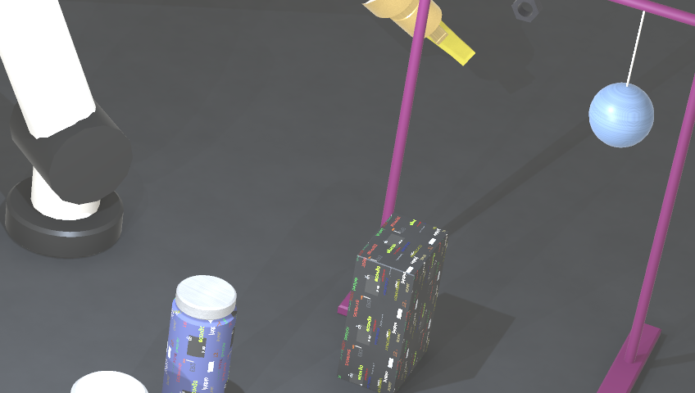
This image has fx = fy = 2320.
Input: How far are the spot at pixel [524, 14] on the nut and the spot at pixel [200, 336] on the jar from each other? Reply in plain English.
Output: From the spot at pixel [524, 14] on the nut to the spot at pixel [200, 336] on the jar it is 0.47 m.
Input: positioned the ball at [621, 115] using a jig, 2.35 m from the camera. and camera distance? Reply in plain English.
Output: The camera sees the ball at [621, 115] at a depth of 2.35 m.
